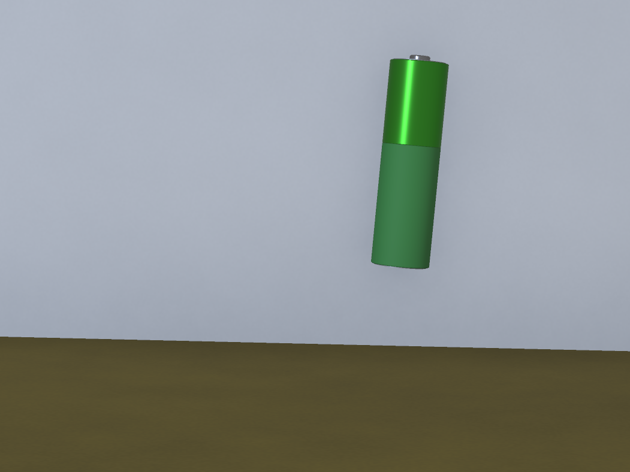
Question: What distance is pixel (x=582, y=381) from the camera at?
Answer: About 31 cm from the camera.

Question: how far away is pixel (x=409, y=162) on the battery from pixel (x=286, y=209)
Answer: Somewhere around 3.5 cm.

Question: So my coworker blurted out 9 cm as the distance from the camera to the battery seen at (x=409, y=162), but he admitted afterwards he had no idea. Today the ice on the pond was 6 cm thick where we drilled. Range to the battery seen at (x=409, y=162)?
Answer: 34 cm or so.

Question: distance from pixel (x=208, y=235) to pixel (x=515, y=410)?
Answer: roughly 10.9 cm

